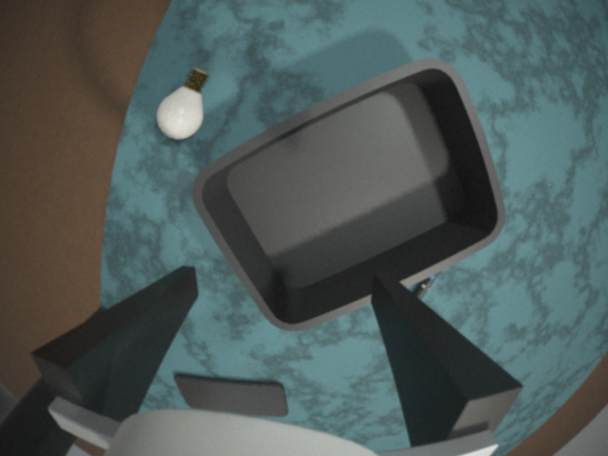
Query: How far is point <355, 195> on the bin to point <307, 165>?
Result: 4.5 cm
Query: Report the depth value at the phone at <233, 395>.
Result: 30.1 cm
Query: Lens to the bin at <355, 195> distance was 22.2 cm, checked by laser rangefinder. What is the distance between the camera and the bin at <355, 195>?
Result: 22.2 cm
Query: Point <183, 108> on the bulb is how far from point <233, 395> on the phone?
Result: 32.1 cm
